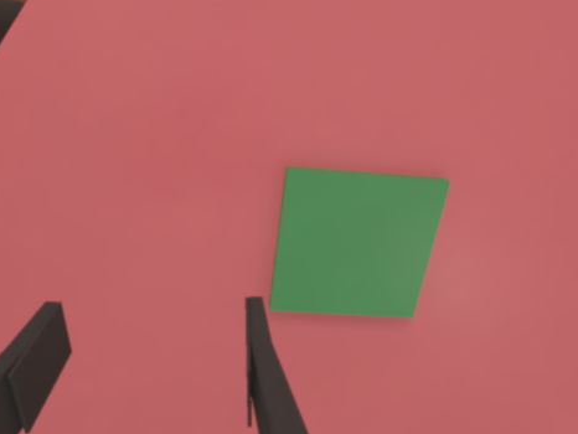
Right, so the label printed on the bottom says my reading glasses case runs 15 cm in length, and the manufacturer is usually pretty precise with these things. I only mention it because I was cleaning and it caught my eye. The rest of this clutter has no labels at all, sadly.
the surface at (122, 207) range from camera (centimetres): 21
